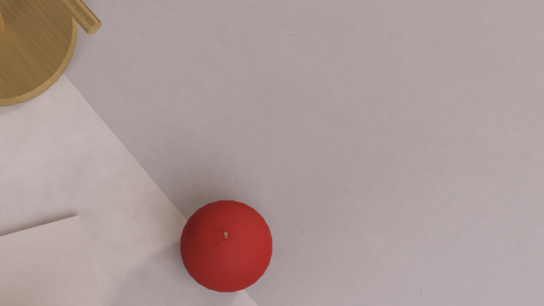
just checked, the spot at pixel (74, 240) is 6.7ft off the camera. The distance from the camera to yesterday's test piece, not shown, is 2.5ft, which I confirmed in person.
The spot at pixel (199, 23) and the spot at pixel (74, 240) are 0.7ft apart.
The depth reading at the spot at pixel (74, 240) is 6.7ft.
